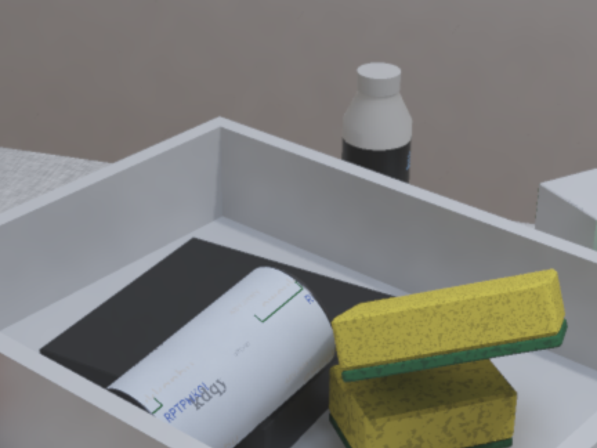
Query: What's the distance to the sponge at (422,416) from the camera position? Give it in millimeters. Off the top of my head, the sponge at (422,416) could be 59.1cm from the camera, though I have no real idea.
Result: 718 mm
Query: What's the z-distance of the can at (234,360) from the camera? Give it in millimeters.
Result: 694 mm
